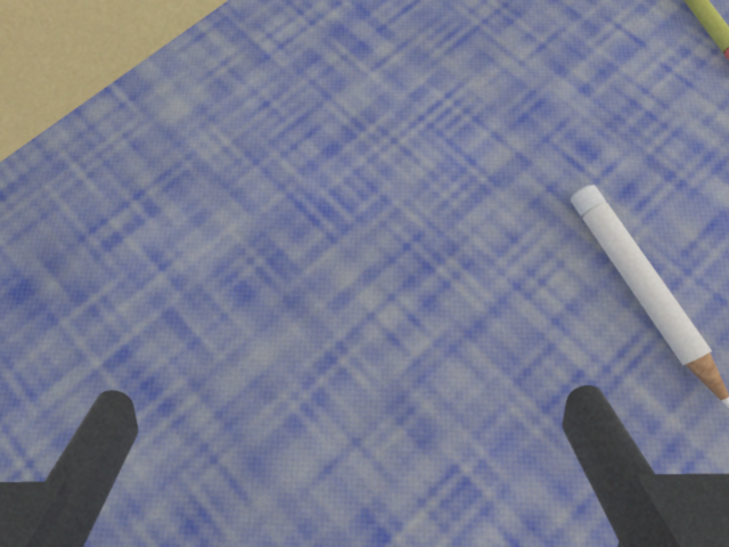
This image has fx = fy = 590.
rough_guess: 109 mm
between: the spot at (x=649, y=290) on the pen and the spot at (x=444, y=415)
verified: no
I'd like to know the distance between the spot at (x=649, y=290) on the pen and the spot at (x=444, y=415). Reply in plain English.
Around 90 mm.
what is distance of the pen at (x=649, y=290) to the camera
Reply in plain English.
Estimated at 223 mm.
